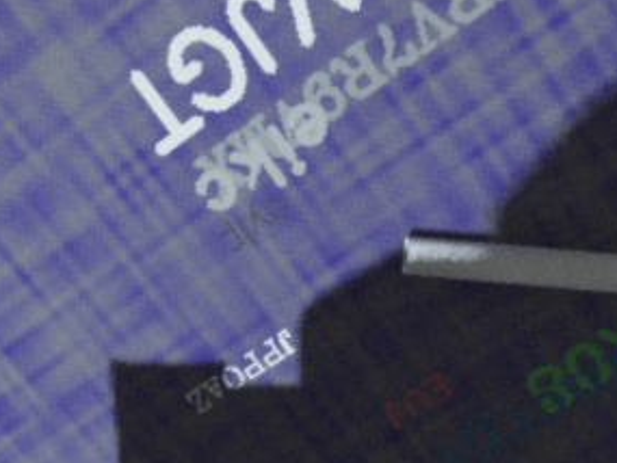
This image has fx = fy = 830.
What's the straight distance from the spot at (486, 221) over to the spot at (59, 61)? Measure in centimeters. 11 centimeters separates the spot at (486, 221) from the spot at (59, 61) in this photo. Using the given value, 11 centimeters.
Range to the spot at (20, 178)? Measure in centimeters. 20.3 centimeters.
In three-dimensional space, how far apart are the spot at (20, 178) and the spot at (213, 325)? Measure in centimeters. 6.1 centimeters
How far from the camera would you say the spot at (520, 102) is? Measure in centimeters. The camera is 19.8 centimeters from the spot at (520, 102).
